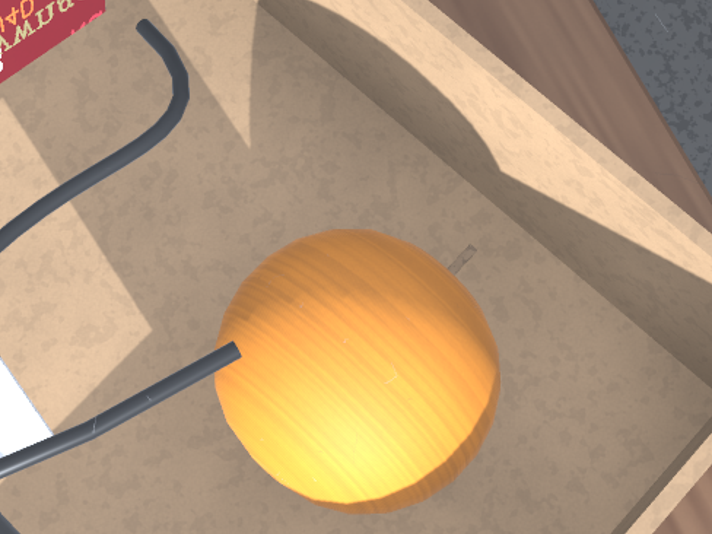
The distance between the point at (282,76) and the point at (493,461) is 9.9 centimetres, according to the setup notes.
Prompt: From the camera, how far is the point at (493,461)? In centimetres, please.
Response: 31.3

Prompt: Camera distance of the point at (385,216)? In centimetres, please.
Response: 33

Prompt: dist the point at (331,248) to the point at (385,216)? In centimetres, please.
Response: 5.5

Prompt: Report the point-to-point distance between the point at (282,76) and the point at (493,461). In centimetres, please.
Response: 9.9

